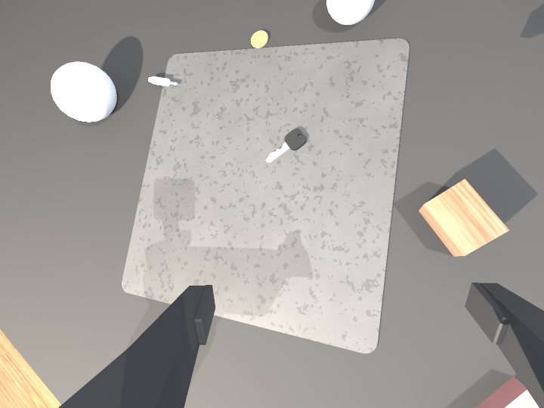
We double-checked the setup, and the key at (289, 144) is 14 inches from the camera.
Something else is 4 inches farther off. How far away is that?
18 inches
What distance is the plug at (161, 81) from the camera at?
16.7 inches
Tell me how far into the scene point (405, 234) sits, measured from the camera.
12.1 inches
